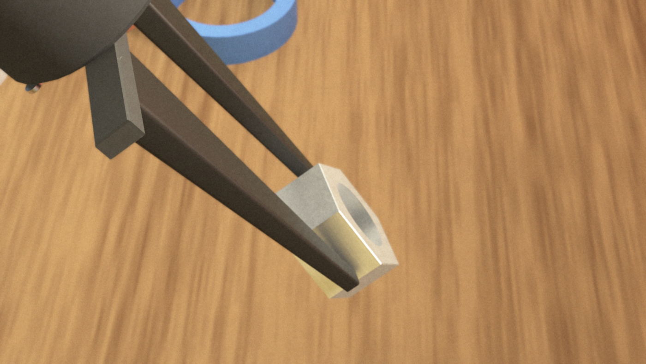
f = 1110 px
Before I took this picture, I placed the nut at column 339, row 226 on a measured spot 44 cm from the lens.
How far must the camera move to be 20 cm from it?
24 cm

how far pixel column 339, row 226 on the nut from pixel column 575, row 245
about 40.9 cm

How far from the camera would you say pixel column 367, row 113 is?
about 90.8 cm

